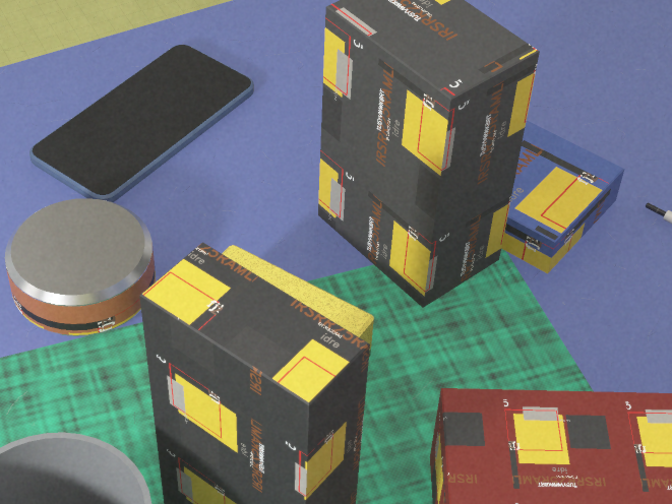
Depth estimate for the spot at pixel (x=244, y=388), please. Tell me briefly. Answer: The range from the camera to the spot at pixel (x=244, y=388) is 525 millimetres.
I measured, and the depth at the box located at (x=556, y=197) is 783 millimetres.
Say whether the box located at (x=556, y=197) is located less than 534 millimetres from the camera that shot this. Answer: no
